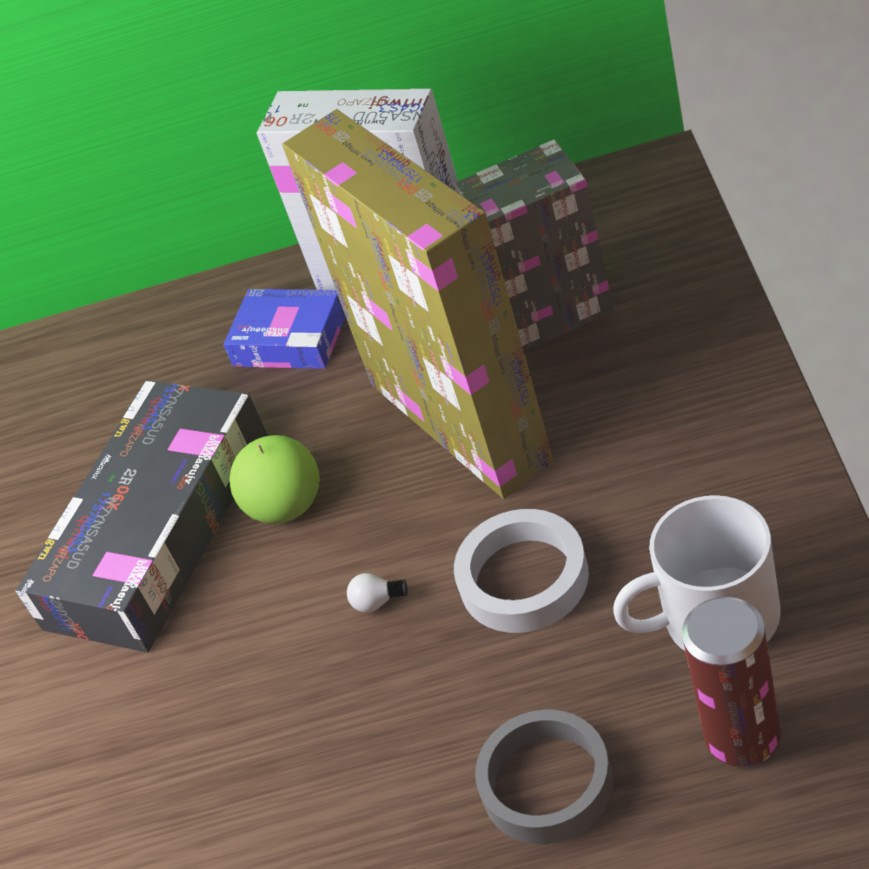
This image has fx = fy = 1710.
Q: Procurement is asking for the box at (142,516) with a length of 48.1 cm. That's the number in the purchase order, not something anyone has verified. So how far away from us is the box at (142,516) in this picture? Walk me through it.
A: Physical size ~ 24.2 cm
Edges: (73, 636), (210, 389)
Size in the image = sqrt((210 - 73)**2 + (636 - 389)**2) = 282 px
Depth = focal length * physical size / size in the image = 1710 * 24.2 / 282 = 146.7 cm
